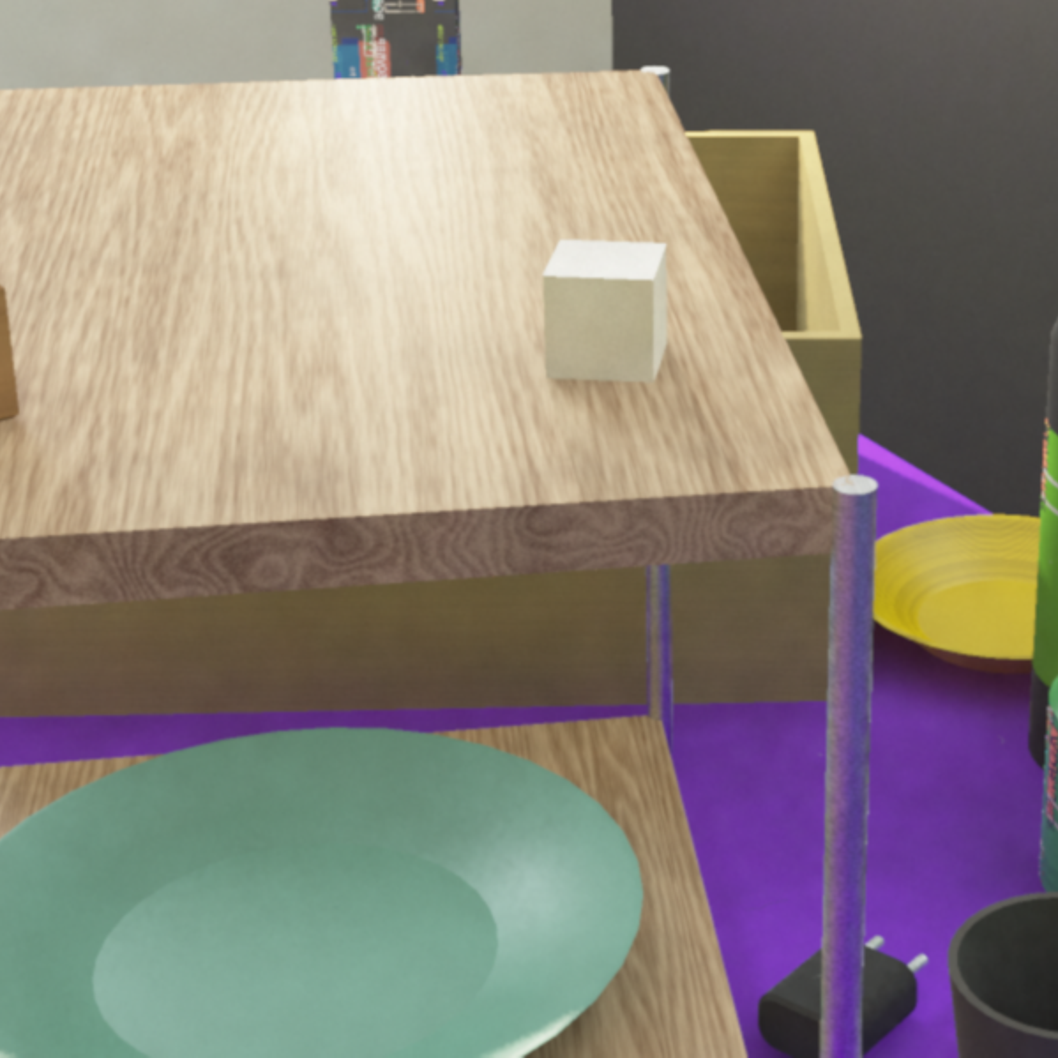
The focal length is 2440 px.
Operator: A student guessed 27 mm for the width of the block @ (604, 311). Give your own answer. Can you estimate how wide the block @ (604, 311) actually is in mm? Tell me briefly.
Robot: Something like 31 mm.
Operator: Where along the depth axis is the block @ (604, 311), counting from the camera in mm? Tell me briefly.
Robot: Close to 622 mm.
